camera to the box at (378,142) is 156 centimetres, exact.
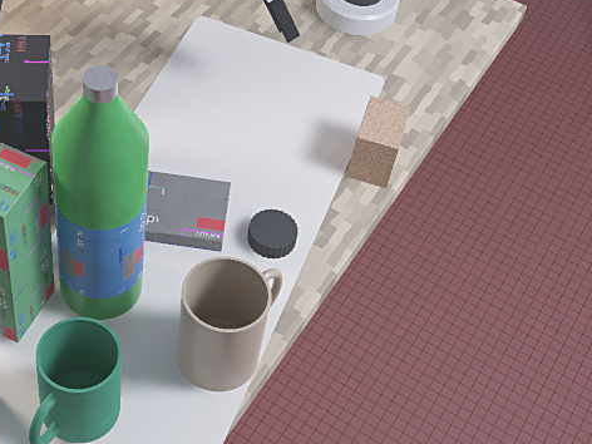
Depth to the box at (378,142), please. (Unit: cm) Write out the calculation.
Distance from the camera = 156.0 cm, as given
So the depth is 156.0 cm.
